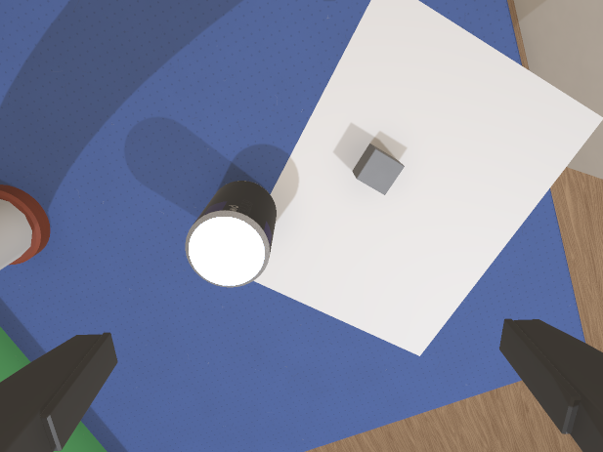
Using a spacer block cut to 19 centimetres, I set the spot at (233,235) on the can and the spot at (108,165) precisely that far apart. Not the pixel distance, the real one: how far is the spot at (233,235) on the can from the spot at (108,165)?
19 centimetres

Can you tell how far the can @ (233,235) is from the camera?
33.3 centimetres

